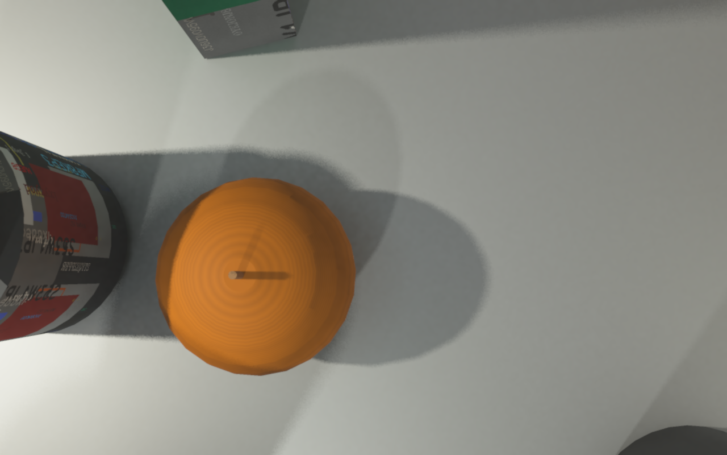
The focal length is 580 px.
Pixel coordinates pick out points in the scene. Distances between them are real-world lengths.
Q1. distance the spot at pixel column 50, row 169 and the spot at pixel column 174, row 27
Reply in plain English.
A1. About 9.4 centimetres.

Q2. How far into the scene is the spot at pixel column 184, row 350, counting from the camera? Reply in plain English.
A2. 24.4 centimetres, roughly.

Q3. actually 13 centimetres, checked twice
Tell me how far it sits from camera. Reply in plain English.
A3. Depth: 13 centimetres.

